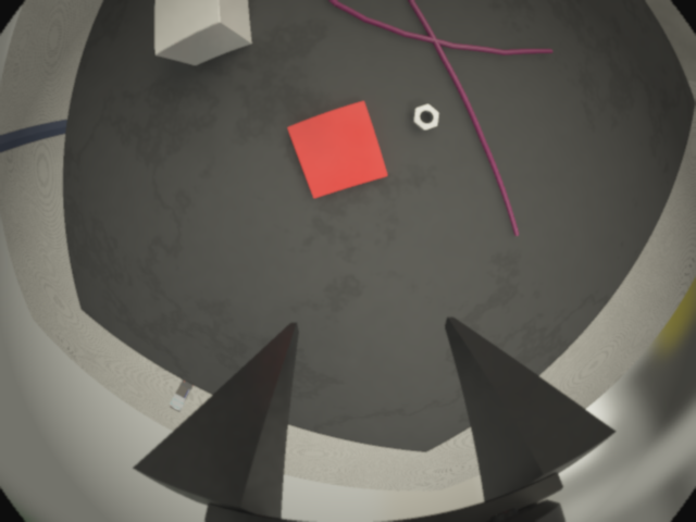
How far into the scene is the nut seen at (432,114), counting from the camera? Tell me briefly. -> I'd estimate 0.151m.
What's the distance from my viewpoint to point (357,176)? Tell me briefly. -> Roughly 0.174m.
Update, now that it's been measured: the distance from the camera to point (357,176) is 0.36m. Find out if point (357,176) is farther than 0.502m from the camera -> no
